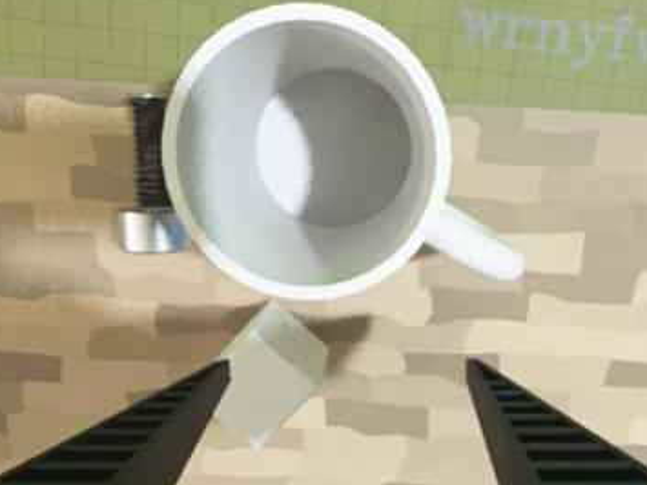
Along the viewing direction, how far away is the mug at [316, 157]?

~22.3 cm

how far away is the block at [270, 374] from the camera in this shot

~20.2 cm

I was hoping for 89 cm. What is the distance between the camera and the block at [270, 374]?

~20.2 cm

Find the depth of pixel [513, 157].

~22 cm

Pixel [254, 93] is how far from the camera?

~19 cm

